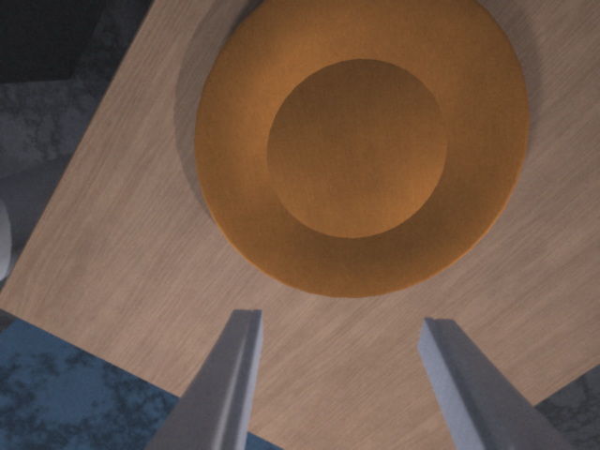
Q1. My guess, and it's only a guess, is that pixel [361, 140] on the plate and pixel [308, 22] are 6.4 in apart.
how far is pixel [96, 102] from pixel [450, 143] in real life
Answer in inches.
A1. 36.4 in

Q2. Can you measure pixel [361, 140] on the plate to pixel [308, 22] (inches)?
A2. 3.7 in

